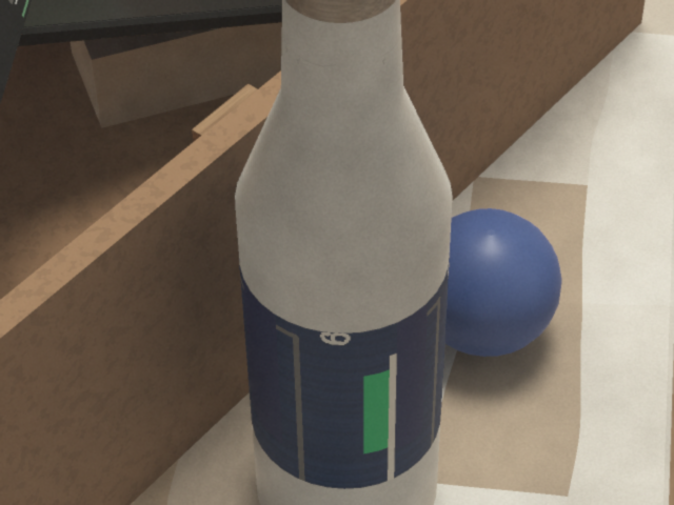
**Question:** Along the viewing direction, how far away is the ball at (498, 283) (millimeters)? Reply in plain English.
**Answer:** The distance between the lens and the ball at (498, 283) is 604 millimetres.

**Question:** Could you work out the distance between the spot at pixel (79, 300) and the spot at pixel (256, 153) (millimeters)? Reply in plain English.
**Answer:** The vector from the spot at pixel (79, 300) to the spot at pixel (256, 153) has a length of 71 millimetres.

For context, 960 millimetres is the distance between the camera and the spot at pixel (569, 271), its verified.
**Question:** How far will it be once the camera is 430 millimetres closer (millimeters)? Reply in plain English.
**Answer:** That comes to 530 millimetres.

